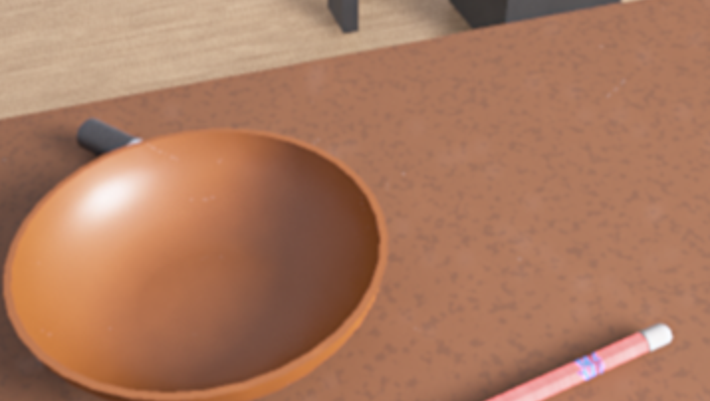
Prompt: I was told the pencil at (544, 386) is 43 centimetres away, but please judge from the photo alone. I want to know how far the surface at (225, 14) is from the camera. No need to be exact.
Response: The depth is 184 centimetres.

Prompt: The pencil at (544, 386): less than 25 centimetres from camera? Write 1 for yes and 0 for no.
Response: 0

